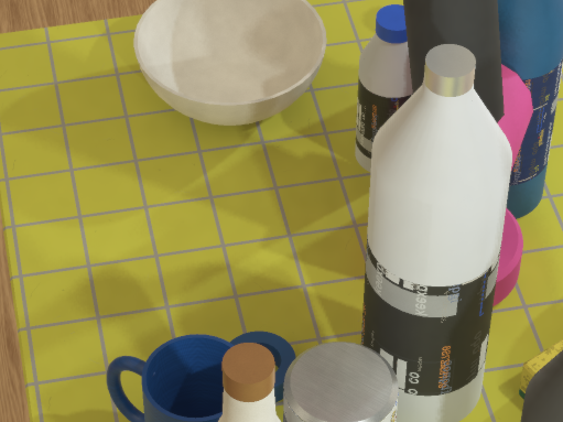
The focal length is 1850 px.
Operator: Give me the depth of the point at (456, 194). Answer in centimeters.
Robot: About 113.6 centimetres.
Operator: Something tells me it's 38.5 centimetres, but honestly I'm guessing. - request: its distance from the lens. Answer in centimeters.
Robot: About 113.6 centimetres.
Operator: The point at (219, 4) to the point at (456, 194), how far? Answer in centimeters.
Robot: About 48.6 centimetres.
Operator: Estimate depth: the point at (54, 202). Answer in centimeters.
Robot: About 145.6 centimetres.
